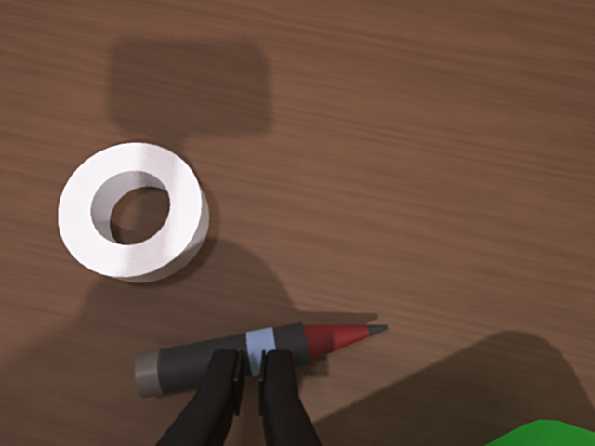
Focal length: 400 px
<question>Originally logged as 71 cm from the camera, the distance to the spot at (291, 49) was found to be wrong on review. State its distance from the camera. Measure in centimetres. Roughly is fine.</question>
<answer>Estimated at 21 cm.</answer>
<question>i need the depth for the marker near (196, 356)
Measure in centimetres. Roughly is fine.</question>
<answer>Depth: 15 cm.</answer>
